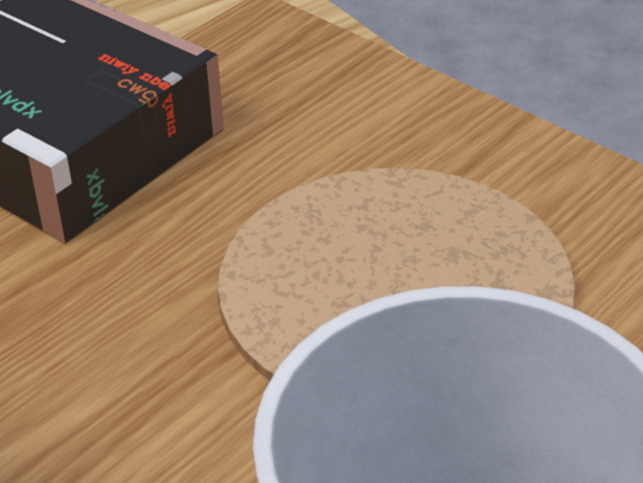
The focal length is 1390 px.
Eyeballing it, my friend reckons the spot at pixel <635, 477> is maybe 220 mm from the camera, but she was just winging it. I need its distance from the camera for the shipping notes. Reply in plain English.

266 mm or so.

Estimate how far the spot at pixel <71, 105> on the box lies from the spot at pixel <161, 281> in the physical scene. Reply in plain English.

62 mm or so.

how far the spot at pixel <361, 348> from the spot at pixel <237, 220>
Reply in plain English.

About 159 mm.

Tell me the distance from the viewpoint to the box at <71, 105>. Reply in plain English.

424 mm.

